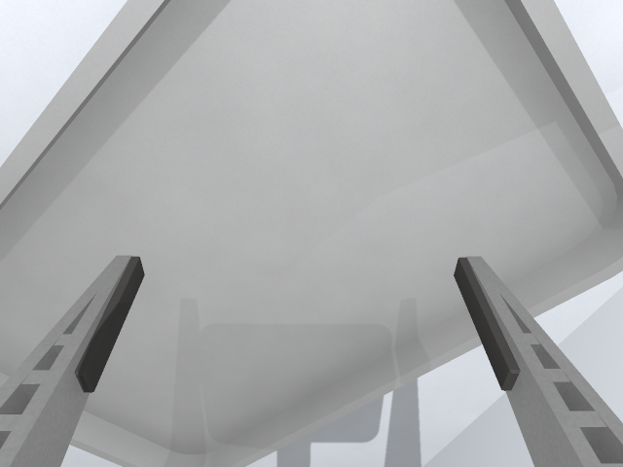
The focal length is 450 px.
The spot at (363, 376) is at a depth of 216 mm.
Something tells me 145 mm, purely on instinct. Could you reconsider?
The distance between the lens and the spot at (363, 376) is 216 mm.
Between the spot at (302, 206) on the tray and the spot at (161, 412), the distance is 151 mm.
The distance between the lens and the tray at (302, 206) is 165 mm.
